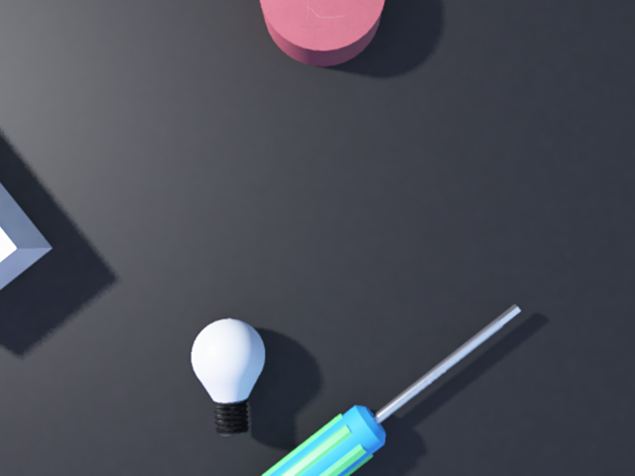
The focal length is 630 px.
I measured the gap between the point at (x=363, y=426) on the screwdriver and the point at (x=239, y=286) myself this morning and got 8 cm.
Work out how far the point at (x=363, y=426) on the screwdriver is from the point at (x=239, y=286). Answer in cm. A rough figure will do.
8 cm.

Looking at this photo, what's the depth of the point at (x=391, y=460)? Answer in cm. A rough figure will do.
27 cm.

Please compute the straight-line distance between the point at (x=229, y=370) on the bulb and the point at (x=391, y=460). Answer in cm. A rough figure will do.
9 cm.

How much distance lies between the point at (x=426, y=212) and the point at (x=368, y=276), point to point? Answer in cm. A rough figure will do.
4 cm.

